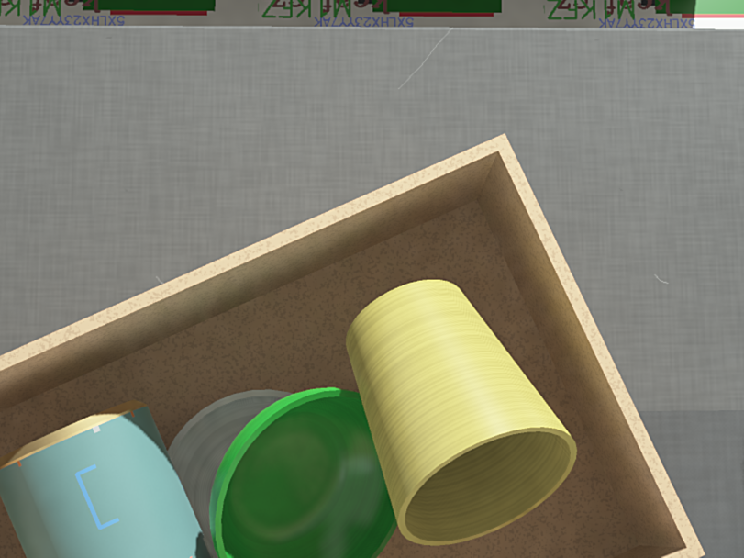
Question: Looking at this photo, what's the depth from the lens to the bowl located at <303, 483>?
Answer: Roughly 806 mm

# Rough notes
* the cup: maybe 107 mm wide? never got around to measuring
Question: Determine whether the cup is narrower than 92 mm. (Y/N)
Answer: Y

